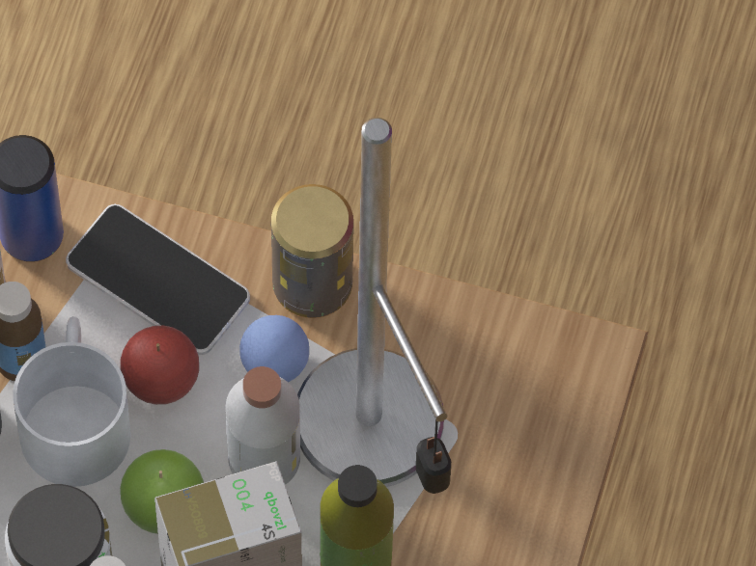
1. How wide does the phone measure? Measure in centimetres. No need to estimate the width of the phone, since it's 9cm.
9cm
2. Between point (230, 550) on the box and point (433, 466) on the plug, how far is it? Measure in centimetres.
Around 22cm
